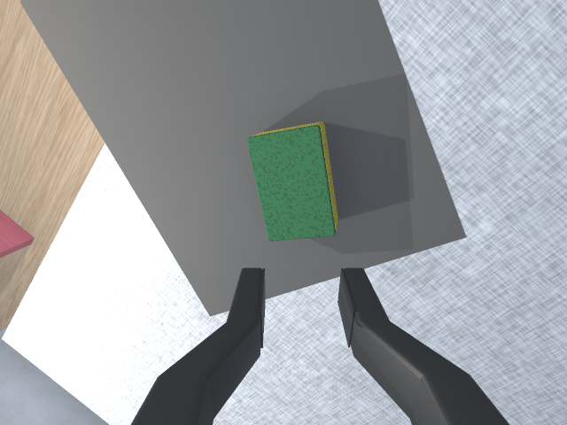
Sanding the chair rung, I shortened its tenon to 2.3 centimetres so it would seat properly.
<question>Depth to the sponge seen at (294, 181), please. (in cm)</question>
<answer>Approx. 27 centimetres</answer>
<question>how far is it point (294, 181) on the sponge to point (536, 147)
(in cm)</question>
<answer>Approx. 20 centimetres</answer>
